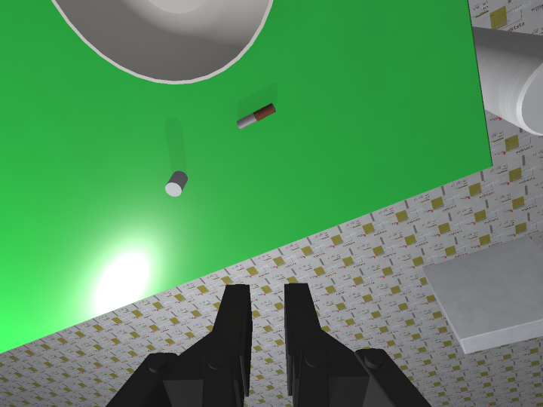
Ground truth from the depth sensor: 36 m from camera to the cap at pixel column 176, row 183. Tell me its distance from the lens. It looks closer to 36 cm, so I'd double-check that 36 m.
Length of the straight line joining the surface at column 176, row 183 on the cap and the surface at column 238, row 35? 17.3 cm
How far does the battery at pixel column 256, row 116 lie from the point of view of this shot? 33.4 cm
